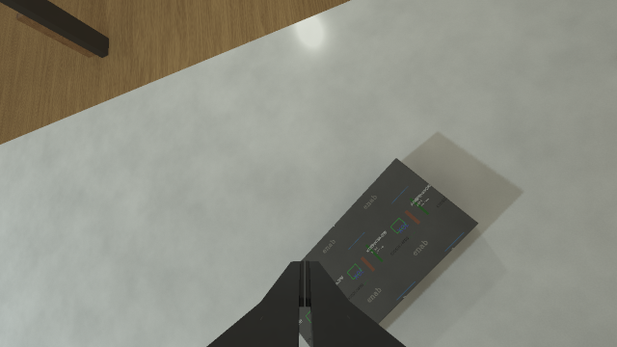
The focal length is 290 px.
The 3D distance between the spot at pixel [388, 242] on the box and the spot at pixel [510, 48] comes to 19.9 cm.
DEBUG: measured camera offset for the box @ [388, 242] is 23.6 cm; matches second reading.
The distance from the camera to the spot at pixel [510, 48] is 25.1 cm.
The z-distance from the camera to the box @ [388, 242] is 23.6 cm.
